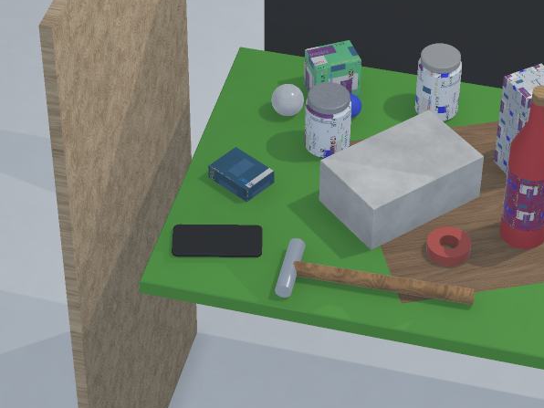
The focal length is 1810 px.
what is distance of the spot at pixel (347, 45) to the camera The distance between the lens and the spot at pixel (347, 45) is 3.22 m.
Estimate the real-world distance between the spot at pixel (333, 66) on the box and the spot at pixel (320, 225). The 3D distance between the spot at pixel (333, 66) on the box and the spot at pixel (320, 225) comes to 0.33 m.
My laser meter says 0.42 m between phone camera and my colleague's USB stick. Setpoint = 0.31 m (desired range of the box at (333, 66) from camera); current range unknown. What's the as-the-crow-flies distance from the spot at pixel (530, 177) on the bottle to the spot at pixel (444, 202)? A string stretched from the spot at pixel (530, 177) on the bottle to the spot at pixel (444, 202) would measure 0.19 m.
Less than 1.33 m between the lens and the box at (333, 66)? no
